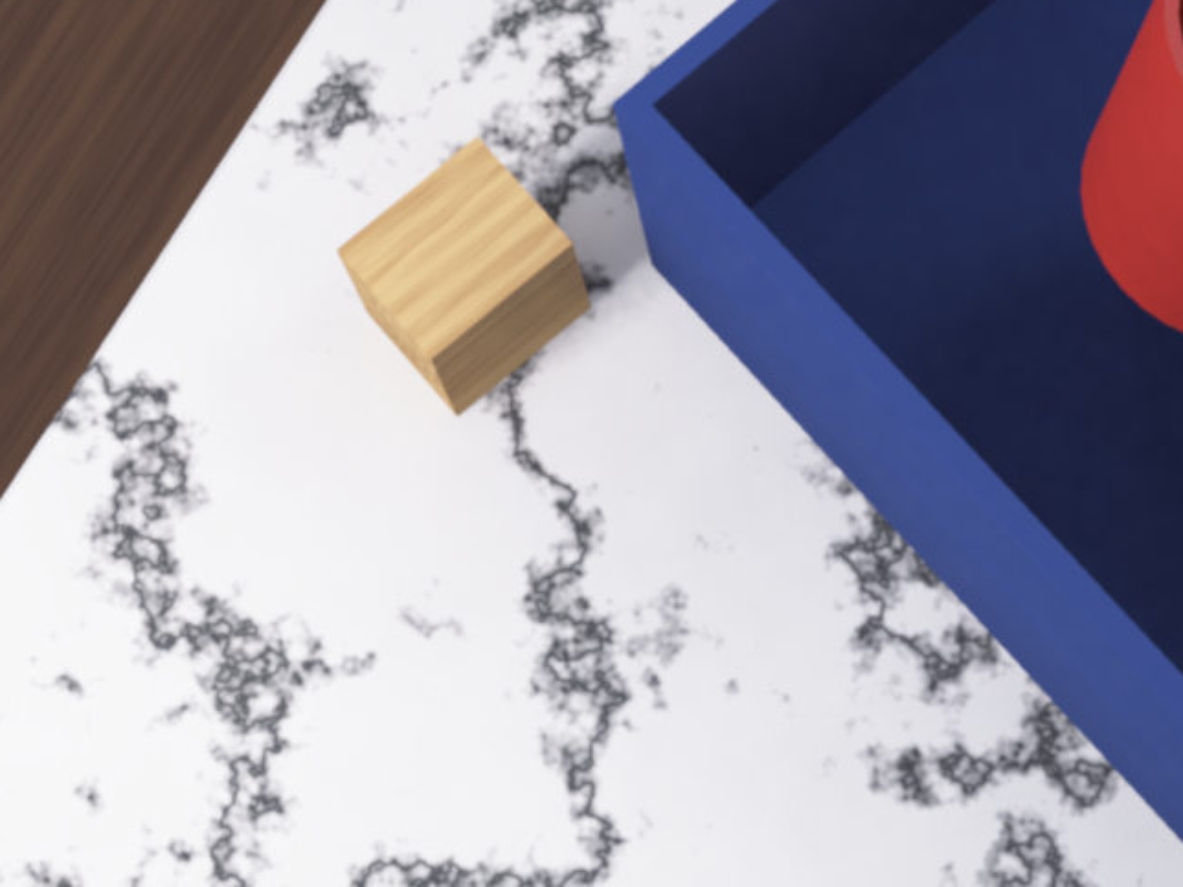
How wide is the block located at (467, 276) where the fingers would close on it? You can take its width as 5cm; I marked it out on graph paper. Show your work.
Real span = 5.0 cm (given)
So the width is 5.0 cm.
